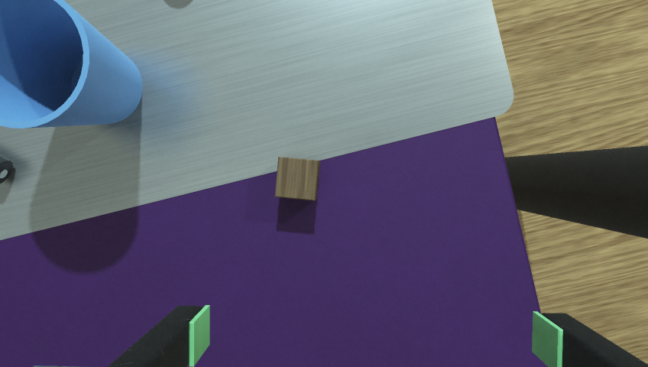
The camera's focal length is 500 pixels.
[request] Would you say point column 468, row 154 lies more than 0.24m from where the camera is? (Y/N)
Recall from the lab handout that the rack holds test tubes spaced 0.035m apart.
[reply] Y
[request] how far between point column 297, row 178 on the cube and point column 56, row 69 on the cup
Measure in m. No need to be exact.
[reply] 0.16m
